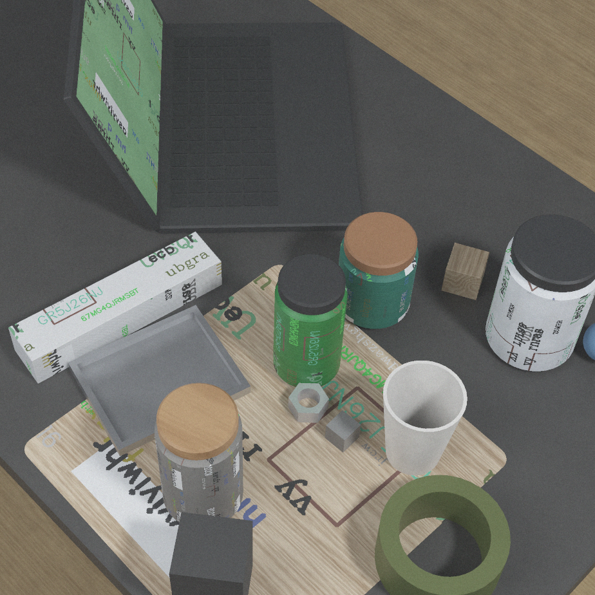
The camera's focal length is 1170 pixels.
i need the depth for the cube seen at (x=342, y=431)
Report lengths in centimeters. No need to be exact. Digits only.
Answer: 104
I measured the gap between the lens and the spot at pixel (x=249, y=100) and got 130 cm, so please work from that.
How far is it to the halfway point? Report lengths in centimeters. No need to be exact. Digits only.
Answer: 65
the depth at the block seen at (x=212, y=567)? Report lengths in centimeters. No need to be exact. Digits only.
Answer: 89
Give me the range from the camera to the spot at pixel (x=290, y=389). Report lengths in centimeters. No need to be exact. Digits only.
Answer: 109
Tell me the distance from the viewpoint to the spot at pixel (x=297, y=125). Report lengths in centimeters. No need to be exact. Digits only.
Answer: 128
